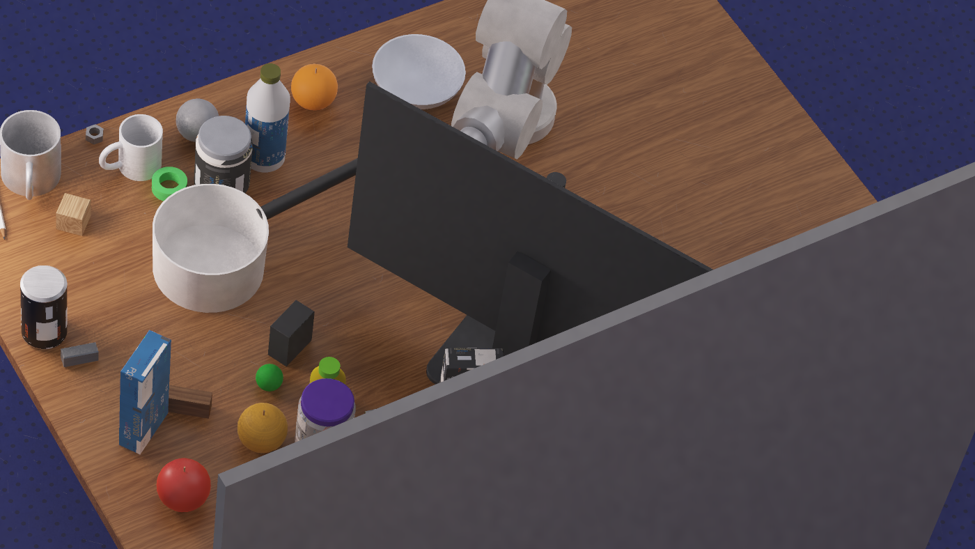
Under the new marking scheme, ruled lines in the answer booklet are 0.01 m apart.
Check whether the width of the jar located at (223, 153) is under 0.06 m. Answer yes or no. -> no
